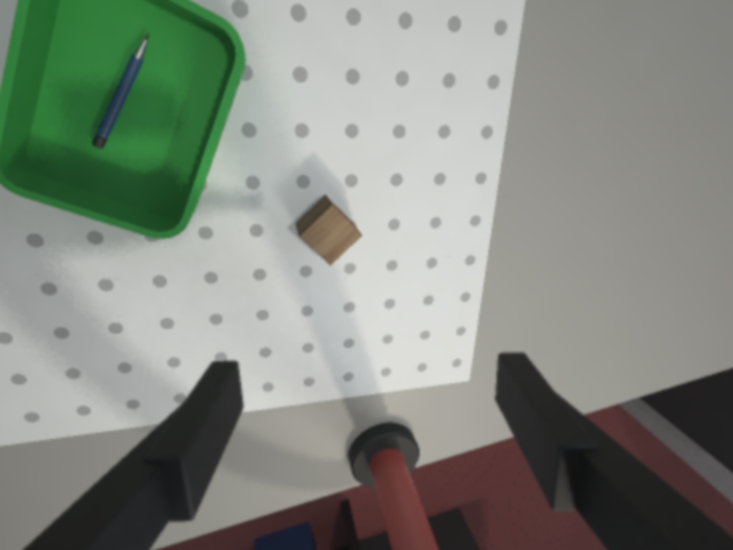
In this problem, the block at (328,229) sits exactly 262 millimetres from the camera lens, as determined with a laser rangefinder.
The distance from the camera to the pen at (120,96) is 225 millimetres.
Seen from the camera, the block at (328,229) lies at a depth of 262 millimetres.
